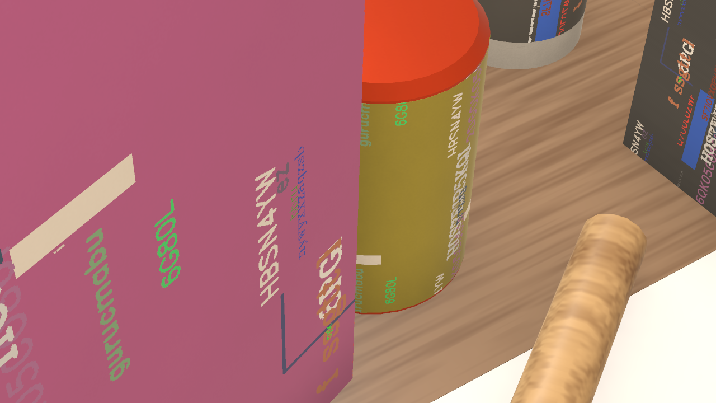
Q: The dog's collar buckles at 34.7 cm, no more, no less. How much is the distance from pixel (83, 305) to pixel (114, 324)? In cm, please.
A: 1.7
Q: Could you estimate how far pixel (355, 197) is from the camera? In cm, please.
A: 40.5
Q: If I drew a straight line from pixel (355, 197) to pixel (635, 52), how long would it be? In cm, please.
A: 24.1
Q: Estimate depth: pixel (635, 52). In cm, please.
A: 60.1
